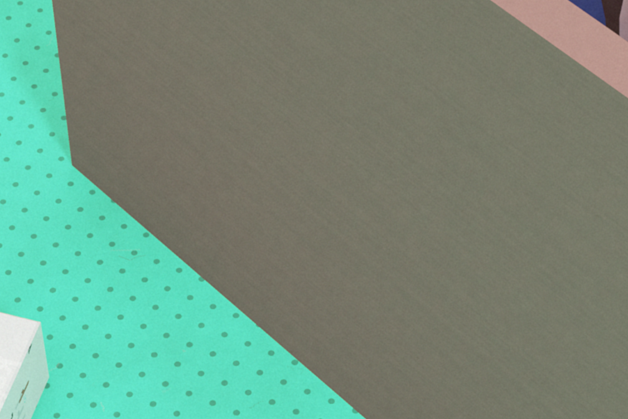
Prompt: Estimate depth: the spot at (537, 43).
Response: 47.7 cm.

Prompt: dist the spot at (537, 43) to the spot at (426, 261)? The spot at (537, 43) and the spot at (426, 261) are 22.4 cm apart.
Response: 22.4 cm.

